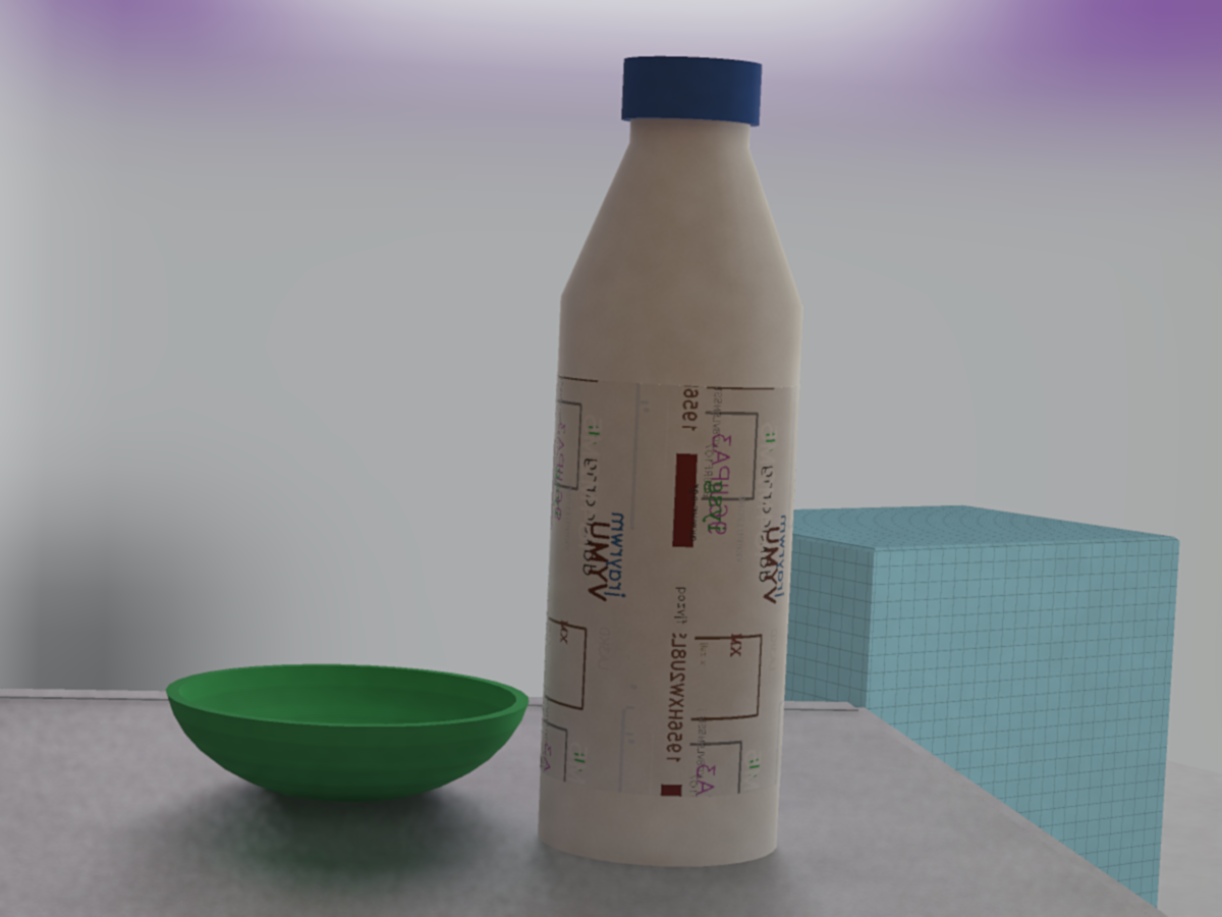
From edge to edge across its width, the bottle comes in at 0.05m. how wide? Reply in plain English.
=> The width of the bottle is 0.05m.
